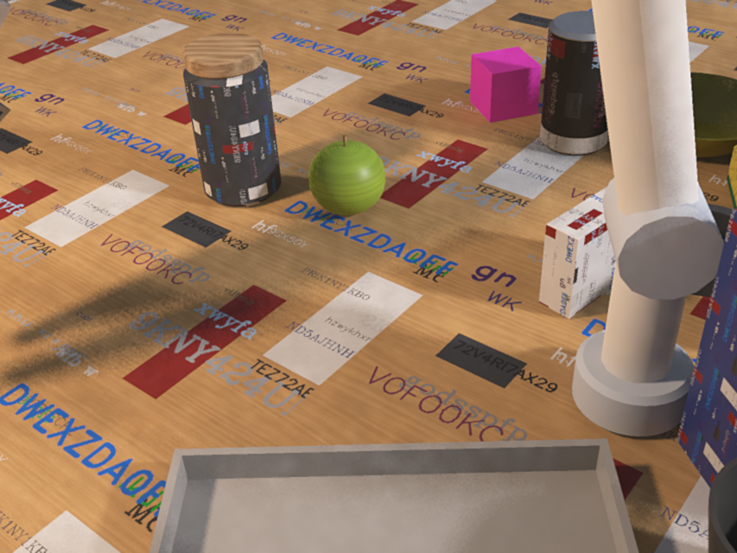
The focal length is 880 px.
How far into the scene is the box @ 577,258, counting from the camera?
622 millimeters
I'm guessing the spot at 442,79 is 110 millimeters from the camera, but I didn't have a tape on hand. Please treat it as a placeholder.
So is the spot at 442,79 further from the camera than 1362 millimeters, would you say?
no
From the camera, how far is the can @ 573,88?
806 millimeters
